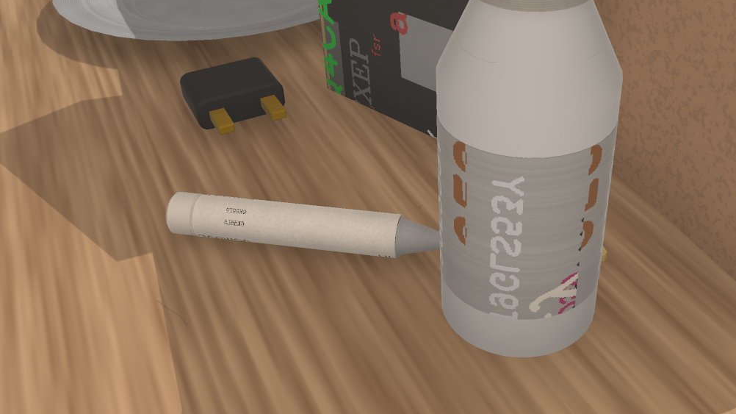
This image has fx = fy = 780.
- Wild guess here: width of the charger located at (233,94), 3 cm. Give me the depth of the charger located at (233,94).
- 32.9 cm.
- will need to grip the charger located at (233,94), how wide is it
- 3.9 cm.
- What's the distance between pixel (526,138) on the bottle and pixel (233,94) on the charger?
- 18.2 cm.
